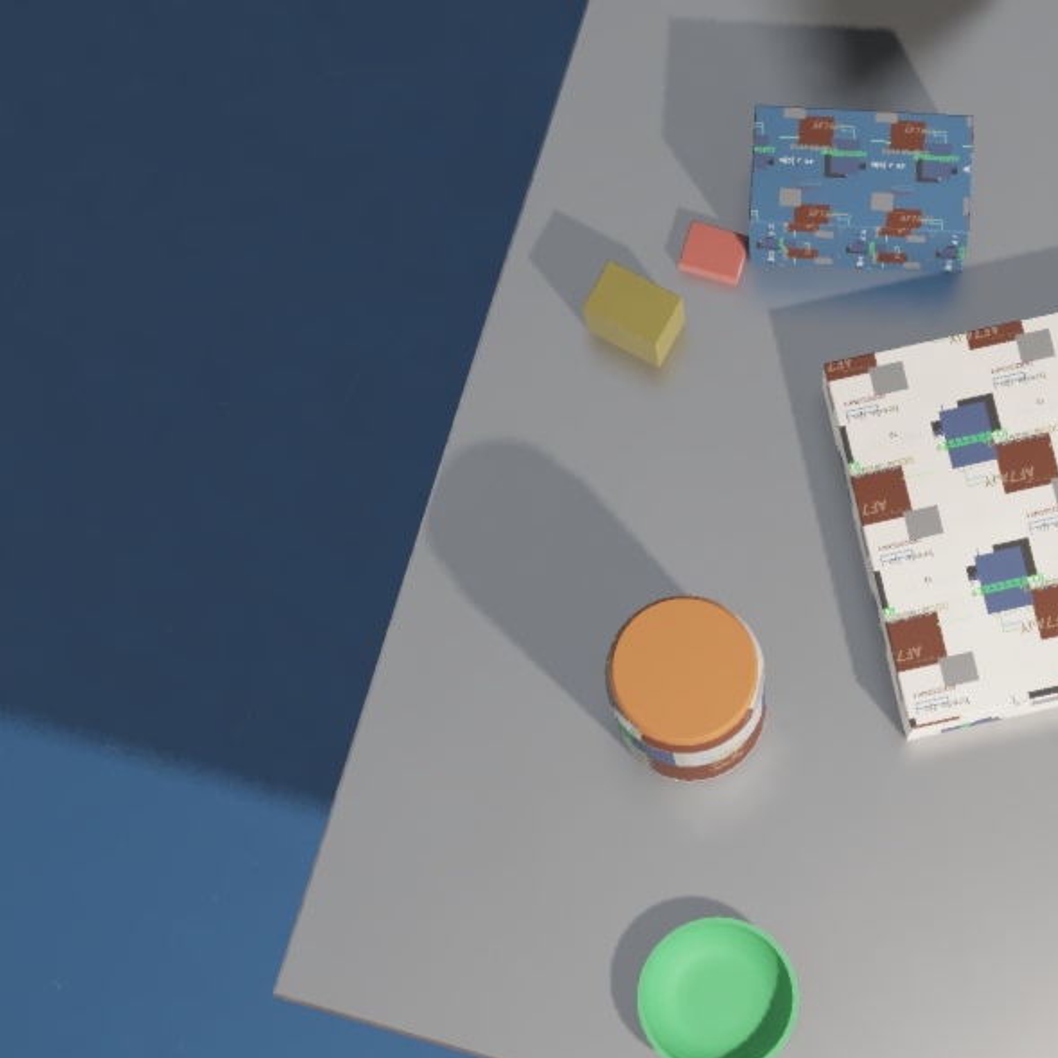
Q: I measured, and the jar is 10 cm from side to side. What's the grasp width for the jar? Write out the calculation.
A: Actual size ≈ 10.0 cm (your figure)
Answer: 10.0 cm
